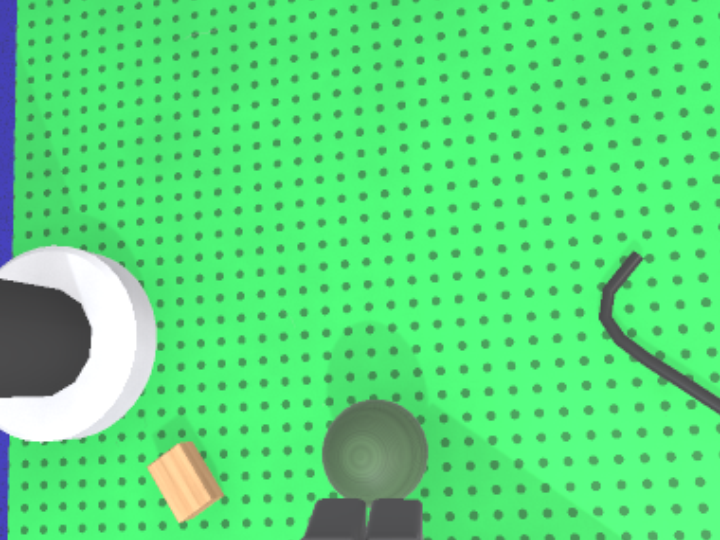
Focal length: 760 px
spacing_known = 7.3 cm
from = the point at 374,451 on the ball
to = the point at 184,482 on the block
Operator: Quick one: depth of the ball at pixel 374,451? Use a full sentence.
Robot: The ball at pixel 374,451 sits 21.2 cm from the camera.
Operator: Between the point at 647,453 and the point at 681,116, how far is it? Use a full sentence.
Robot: Measured in 3D, the distance from the point at 681,116 to the point at 647,453 is 10.5 cm.
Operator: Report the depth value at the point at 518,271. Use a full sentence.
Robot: The z-distance from the camera to the point at 518,271 is 23.9 cm.
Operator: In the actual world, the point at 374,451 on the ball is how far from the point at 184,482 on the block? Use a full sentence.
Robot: The 3D distance between the point at 374,451 on the ball and the point at 184,482 on the block comes to 7.3 cm.
